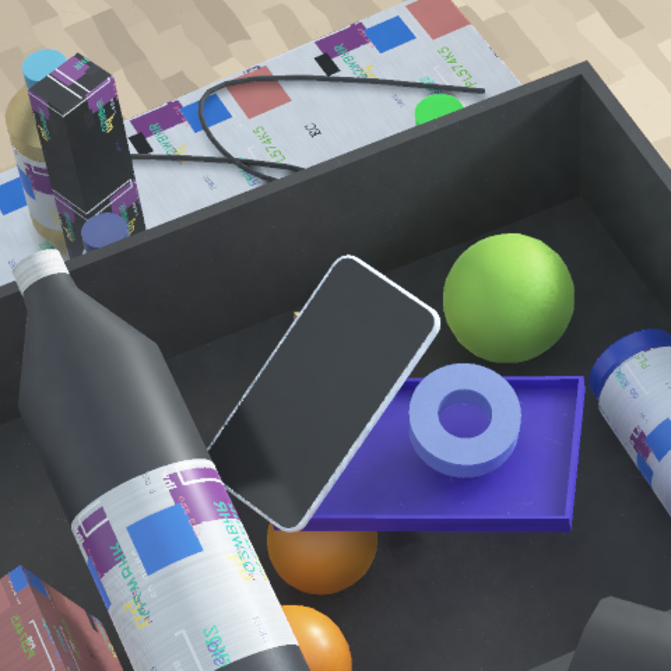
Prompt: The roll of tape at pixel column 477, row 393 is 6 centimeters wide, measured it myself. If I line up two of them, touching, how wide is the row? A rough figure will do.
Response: 12 centimeters

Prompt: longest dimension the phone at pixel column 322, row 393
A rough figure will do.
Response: 14 centimeters

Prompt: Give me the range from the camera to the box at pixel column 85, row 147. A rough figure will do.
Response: 138 centimeters

